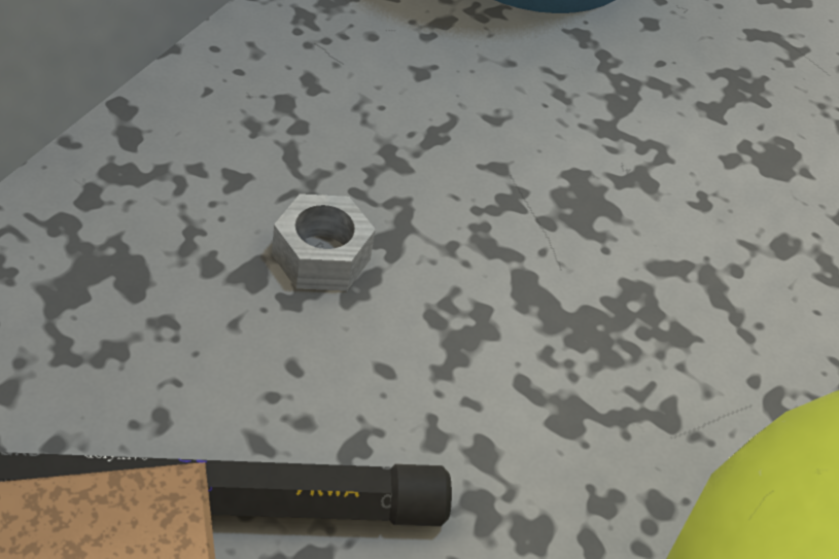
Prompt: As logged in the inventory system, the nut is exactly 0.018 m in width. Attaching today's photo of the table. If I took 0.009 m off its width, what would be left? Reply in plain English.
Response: That comes to 0.009 m.

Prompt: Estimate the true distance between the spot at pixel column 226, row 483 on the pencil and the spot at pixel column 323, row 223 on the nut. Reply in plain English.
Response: It comes to 0.062 m.

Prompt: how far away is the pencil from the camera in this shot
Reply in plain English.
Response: That's 0.195 m.

